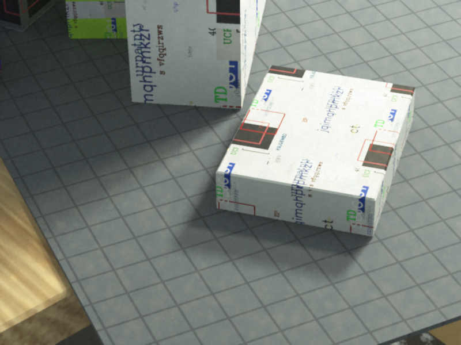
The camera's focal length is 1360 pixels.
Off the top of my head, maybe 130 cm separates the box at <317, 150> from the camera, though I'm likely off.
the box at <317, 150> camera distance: 63 cm
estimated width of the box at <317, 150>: 8 cm
